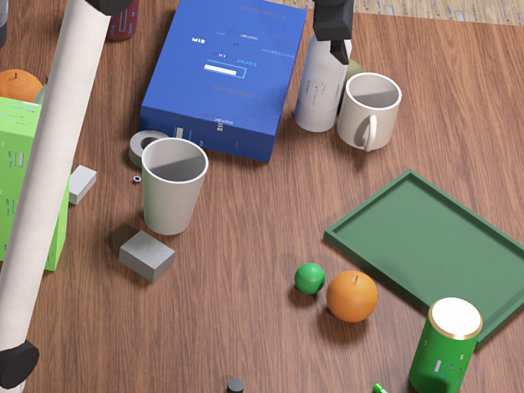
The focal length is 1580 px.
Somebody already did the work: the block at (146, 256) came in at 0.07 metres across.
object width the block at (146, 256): 0.07 metres
